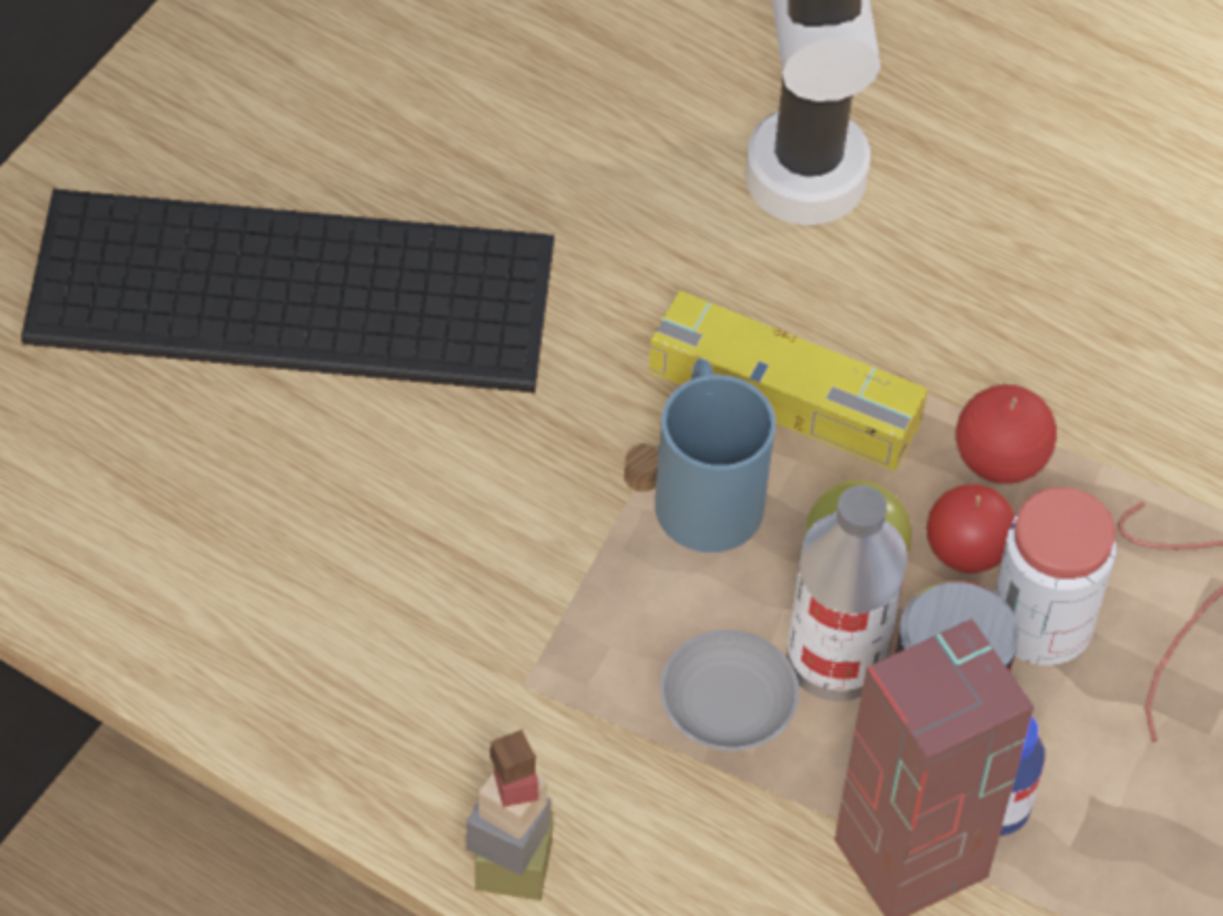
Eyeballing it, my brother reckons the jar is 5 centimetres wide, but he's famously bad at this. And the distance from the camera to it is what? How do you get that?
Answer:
Physical size ≈ 6.5 cm
Edge pixels: (1003, 563), (1103, 588)
Size in the image = sqrt((1103 - 1003)^2 + (588 - 563)^2) = 103 px
Focal length ≈ 3740 px
Depth = focal length * physical size / size in the image = 3740 * 6.5 / 103 = 236.0 cm
